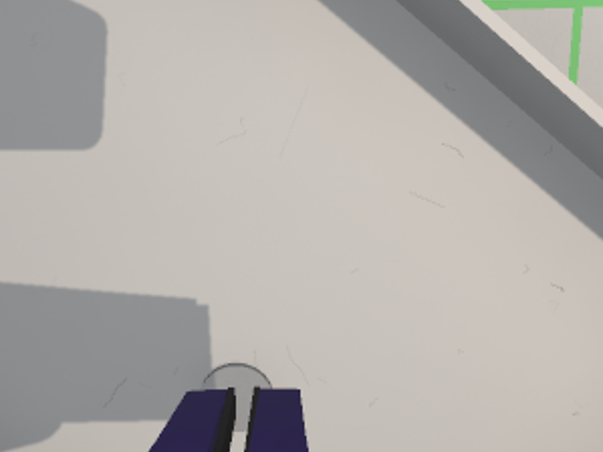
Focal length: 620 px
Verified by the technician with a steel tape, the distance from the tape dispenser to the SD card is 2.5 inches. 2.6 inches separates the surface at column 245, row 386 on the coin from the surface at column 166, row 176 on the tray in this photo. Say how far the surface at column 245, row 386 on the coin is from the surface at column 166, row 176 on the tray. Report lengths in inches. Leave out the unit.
2.6
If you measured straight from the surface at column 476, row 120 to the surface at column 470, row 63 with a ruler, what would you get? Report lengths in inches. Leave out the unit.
0.6
